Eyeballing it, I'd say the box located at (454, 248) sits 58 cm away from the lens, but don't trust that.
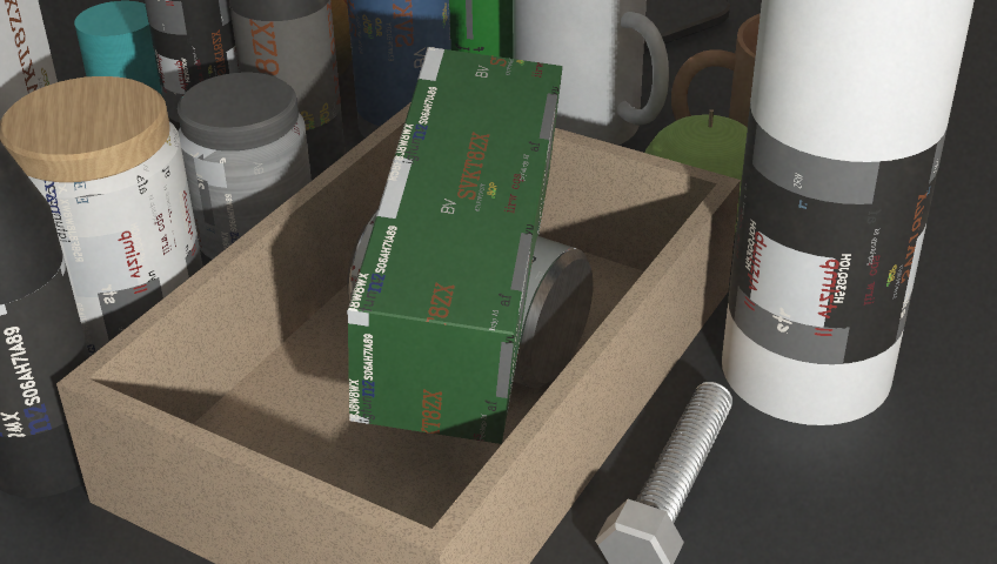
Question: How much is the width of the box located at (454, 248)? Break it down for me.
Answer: Distance from the camera ≈ 59.1 cm
Opposite edges: (373, 228), (531, 256)
Apparent span = √((531 - 373)² + (256 - 228)²) = 160 px
Focal length ≈ 1350 px
Physical span = distance from the camera · apparent span / focal length = 59.1 · 160 / 1350 = 7.0 cm
